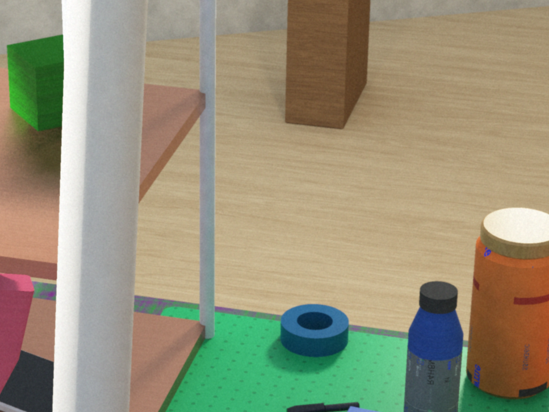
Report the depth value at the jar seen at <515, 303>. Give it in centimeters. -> Estimated at 144.8 centimeters.
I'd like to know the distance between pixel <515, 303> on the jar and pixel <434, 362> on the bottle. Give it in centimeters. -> Estimated: 9.4 centimeters.
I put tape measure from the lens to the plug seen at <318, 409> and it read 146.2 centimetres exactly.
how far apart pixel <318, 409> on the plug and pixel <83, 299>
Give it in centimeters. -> I get 47.9 centimeters.
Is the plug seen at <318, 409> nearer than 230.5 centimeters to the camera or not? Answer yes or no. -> yes
